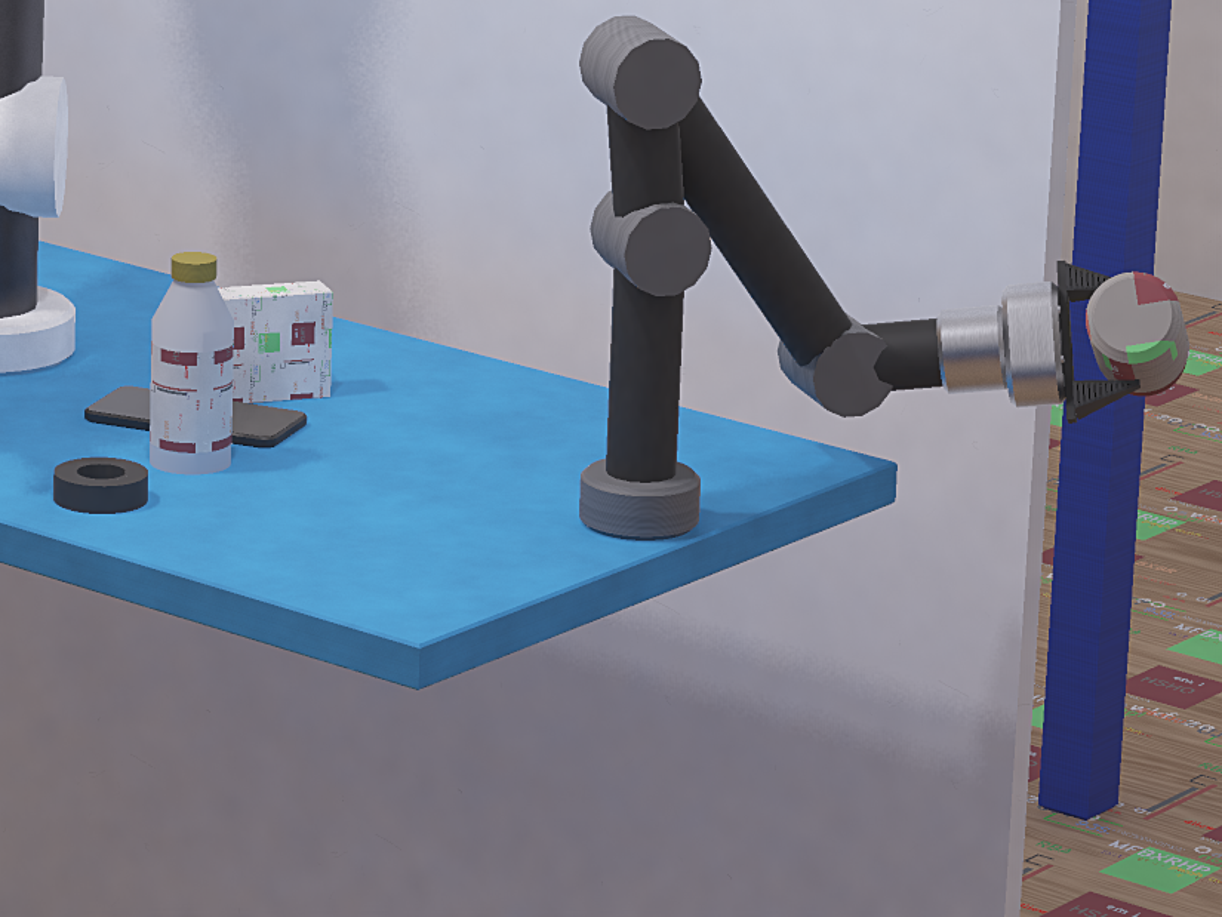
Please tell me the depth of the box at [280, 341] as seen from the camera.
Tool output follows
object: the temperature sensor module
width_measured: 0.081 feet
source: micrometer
About 13.3 feet.
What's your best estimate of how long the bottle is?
About 0.5 feet.
